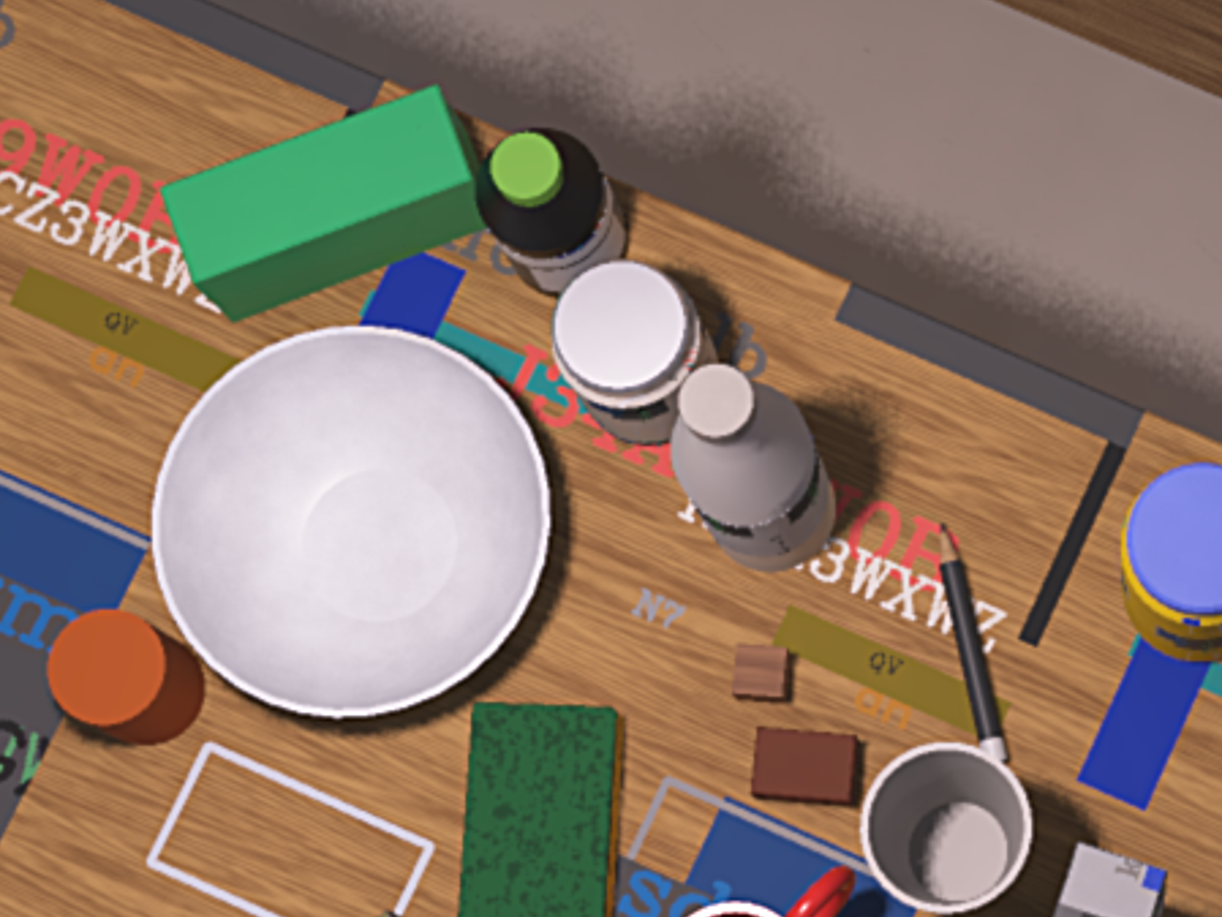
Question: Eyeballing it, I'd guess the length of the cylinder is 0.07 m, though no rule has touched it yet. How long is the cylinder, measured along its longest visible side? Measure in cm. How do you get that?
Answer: Depth: about 164.8 cm
Opposite edges: (55, 641), (196, 711)
Size in the image = sqrt((196 - 55)^2 + (711 - 641)^2) = 157 px
Focal length: about 3680 px
Physical size = depth * size in the image / focal length = 164.8 * 157 / 3680 = 7.0 cm
